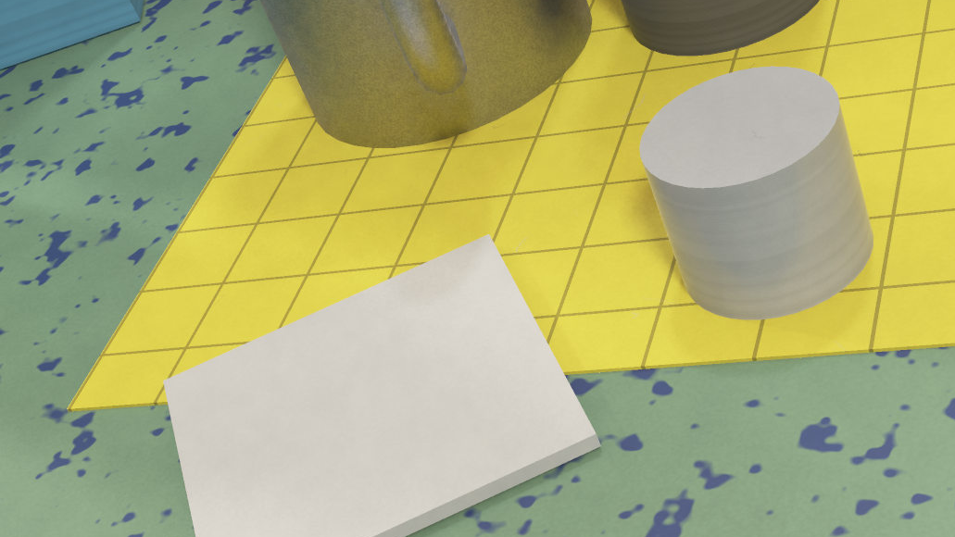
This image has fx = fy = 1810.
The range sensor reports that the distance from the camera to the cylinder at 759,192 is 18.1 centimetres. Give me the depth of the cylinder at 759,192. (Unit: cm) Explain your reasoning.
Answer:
Depth = 18.1 cm, as given
So the depth is 18.1 cm.
